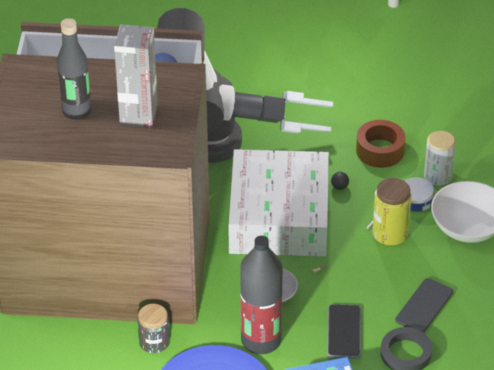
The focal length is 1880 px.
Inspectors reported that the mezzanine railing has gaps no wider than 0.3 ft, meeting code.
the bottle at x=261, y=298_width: 0.3 ft
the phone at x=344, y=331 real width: 0.2 ft
